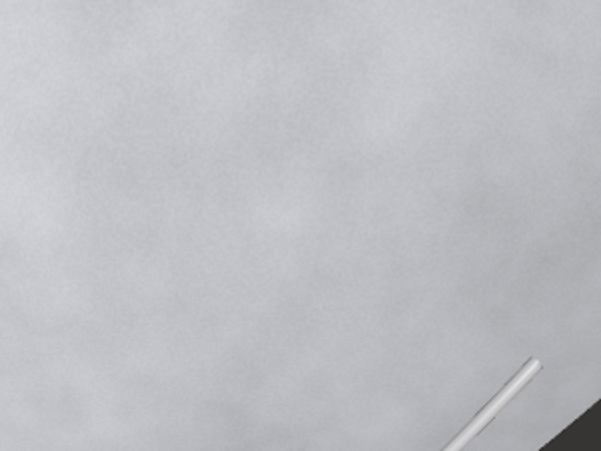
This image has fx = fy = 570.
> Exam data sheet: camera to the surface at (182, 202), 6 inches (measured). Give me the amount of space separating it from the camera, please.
6 inches
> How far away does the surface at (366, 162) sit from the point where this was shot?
About 6 inches
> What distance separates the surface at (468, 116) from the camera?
About 6 inches
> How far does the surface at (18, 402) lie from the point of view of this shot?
About 7 inches
